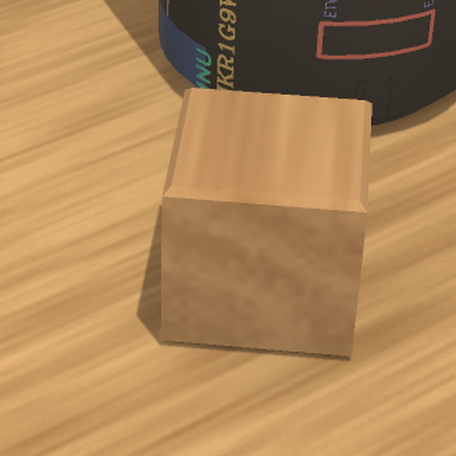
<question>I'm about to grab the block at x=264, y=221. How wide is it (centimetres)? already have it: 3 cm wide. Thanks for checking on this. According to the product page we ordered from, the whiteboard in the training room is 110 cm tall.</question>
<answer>3 cm</answer>
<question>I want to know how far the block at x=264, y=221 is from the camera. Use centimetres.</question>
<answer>24 cm</answer>
